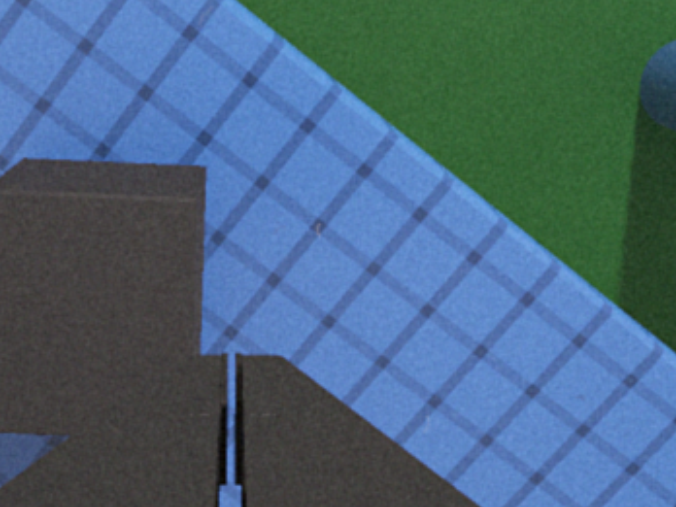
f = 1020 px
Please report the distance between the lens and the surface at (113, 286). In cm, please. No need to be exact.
24 cm.
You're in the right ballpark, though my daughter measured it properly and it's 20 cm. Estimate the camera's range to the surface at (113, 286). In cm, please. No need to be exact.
20 cm.
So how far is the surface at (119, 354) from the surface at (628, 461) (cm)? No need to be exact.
13 cm.
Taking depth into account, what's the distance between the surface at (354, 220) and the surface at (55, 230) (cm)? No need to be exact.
7 cm.
